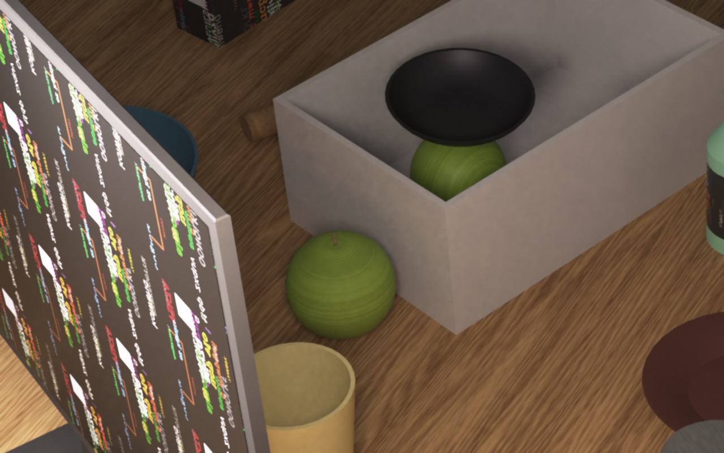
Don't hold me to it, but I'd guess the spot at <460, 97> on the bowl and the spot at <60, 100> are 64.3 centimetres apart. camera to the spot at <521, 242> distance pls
159.7 centimetres

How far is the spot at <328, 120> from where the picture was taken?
169 centimetres

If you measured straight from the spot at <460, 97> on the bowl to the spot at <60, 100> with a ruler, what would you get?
61.7 centimetres

